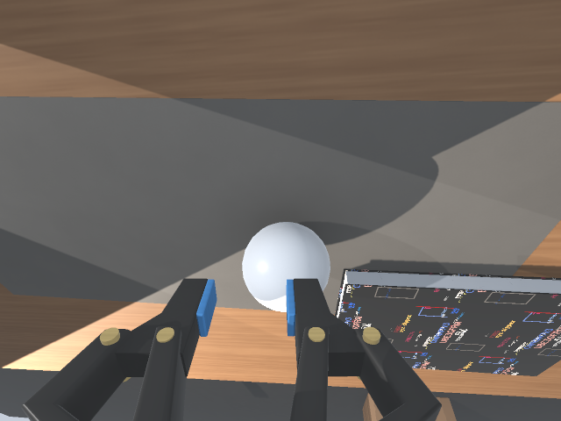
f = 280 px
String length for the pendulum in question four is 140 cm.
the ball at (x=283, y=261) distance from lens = 15.4 cm.
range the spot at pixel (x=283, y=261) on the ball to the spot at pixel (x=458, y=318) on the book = 17.6 cm.
